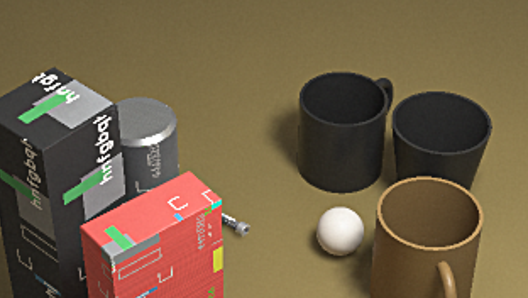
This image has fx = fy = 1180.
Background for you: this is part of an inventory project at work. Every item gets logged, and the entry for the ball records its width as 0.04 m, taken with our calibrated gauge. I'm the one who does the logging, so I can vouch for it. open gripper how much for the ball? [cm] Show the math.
Physical span ≈ 4.0 cm (from the question)
So the width is 4.0 cm.
